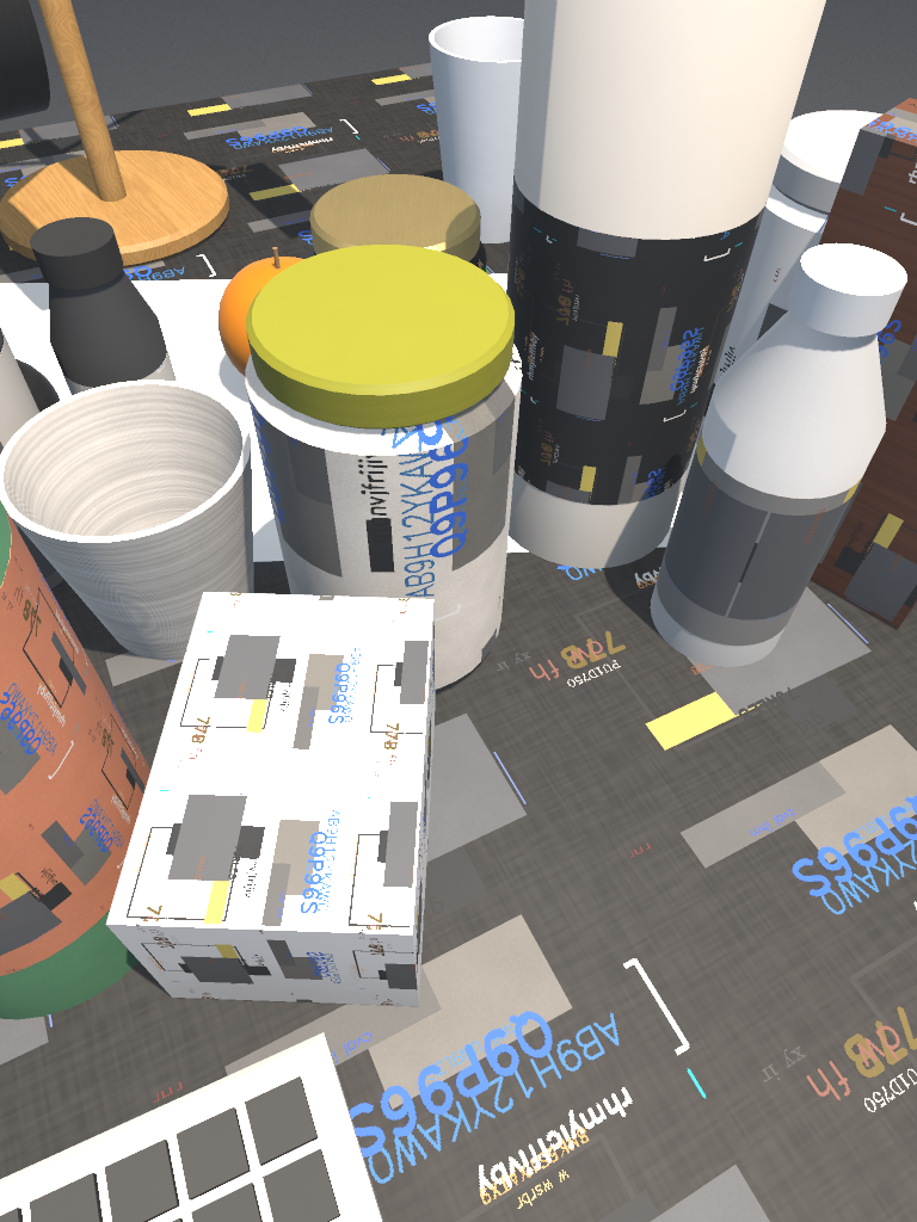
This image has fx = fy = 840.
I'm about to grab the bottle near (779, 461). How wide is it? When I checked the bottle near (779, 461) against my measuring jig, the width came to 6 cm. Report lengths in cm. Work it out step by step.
Actual span = 6.0 cm, as given
Answer: 6.0 cm
